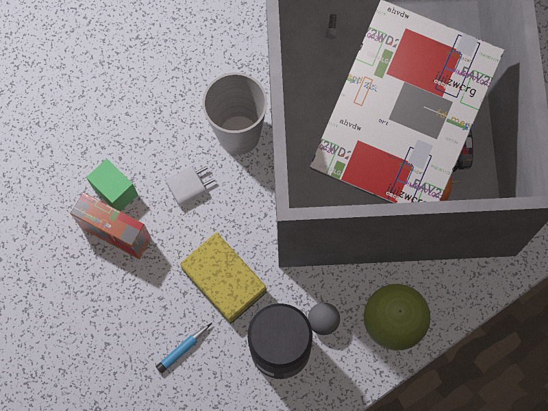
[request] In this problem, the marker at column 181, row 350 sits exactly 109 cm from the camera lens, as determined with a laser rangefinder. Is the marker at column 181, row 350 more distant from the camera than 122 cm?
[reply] no
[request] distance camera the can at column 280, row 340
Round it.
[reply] 101 cm
